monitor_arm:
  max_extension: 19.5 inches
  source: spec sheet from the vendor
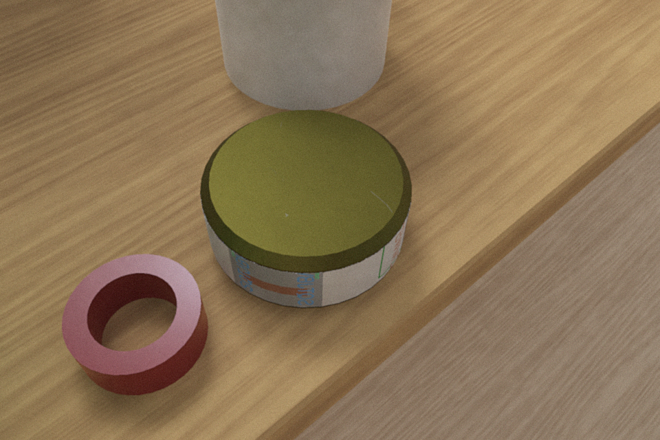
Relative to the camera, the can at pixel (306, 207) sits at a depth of 8.8 inches.
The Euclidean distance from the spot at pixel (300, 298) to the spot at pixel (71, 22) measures 9.4 inches.
